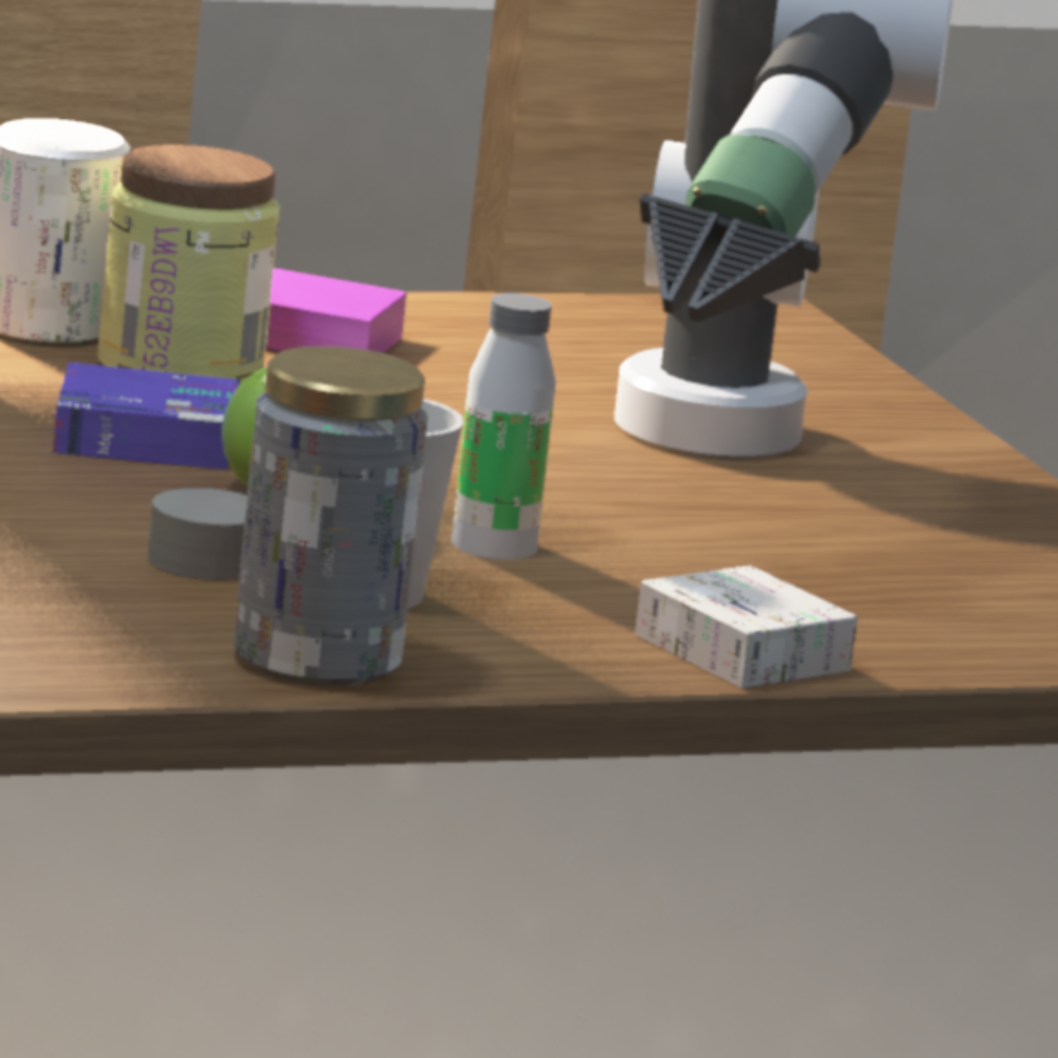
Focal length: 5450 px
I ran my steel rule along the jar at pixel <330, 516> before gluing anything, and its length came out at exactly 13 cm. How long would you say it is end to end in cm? 13 centimetres.
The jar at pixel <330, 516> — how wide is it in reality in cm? 7 centimetres.
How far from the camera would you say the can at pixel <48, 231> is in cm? 249 centimetres.
